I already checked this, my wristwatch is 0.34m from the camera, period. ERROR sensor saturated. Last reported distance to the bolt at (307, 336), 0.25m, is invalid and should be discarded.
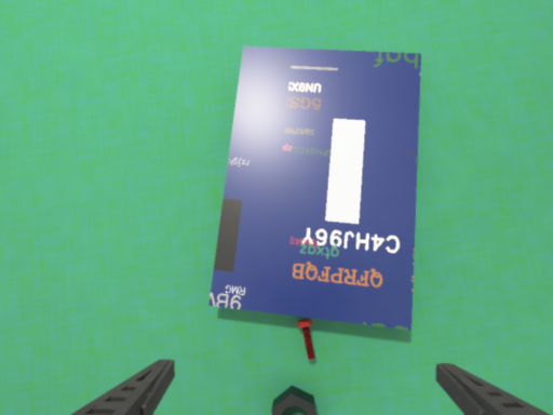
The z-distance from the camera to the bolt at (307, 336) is 0.2m.
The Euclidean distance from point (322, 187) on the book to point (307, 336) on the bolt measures 0.09m.
